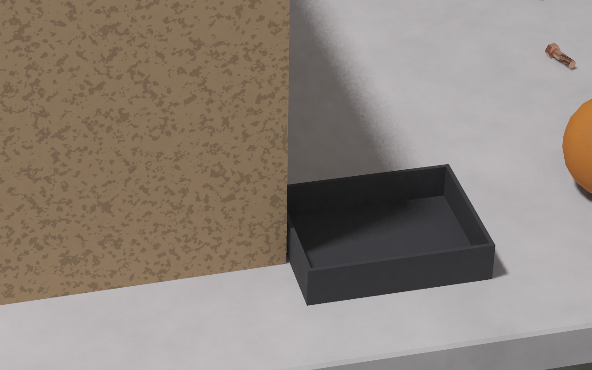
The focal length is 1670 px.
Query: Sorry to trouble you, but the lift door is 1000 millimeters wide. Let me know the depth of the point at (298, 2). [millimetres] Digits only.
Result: 1245
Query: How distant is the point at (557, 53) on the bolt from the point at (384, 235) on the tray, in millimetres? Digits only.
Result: 249
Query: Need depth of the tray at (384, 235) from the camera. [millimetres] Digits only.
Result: 1001
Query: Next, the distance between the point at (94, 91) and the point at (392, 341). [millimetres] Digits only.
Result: 213
